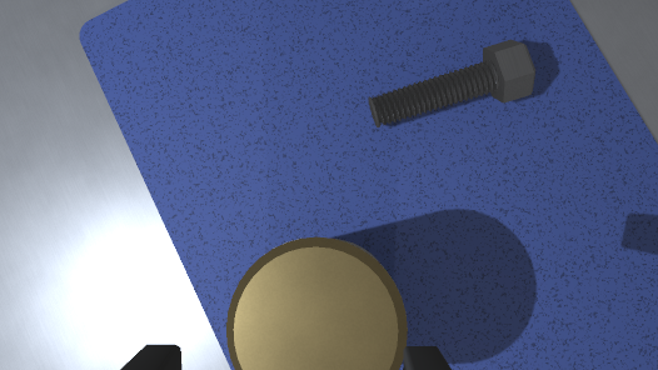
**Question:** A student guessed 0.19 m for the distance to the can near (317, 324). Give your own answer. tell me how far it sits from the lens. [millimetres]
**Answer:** About 214 mm

